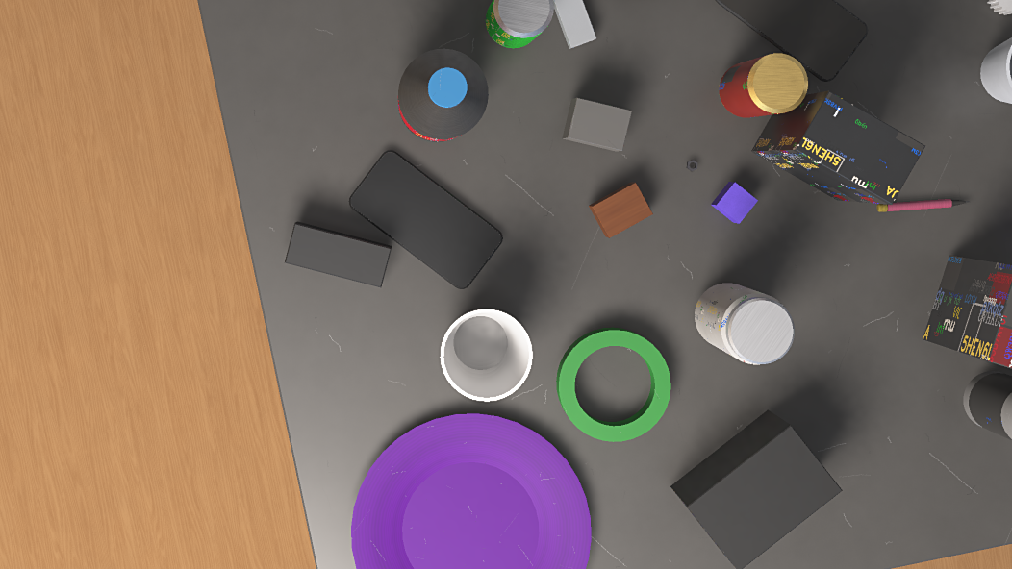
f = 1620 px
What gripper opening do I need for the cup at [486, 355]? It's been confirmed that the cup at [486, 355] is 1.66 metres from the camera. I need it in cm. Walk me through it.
Depth ≈ 166.0 cm (your figure)
Endpoints: (441, 355), (531, 355)
Size in the image = 531 − 441 = 90 px
Physical size = depth × size in the image ÷ focal length = 166.0 × 90 ÷ 1620 = 9.2 cm
